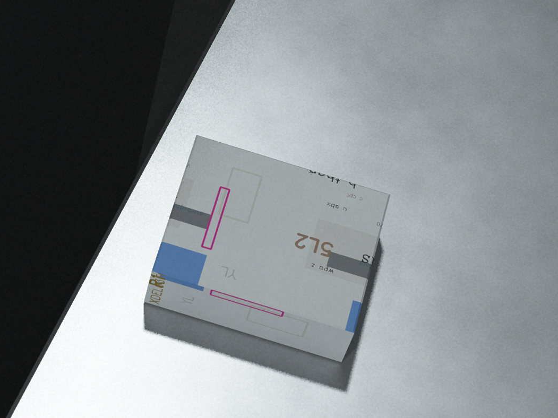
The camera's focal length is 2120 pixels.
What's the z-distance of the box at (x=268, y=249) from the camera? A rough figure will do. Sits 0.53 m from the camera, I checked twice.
Based on your figure, 0.53 m.
